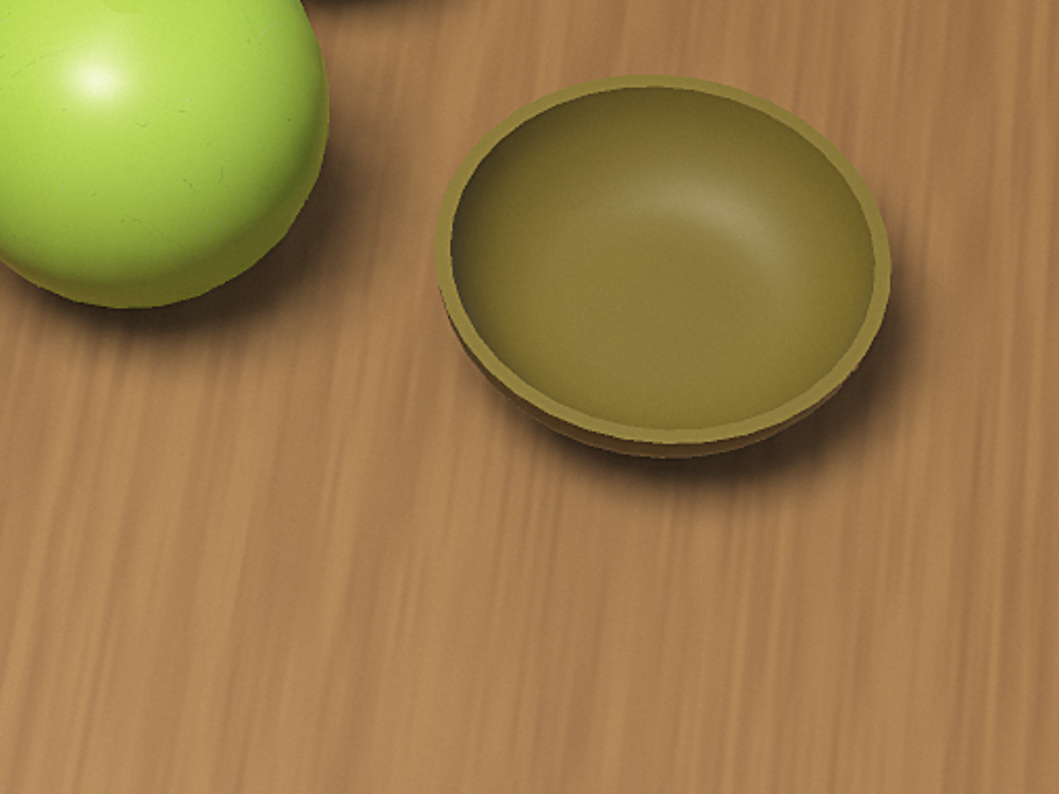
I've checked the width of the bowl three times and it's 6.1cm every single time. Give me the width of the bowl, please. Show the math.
Real span ~ 6.1 cm (given)
No estimate is needed, so the answer is 6.1 cm.
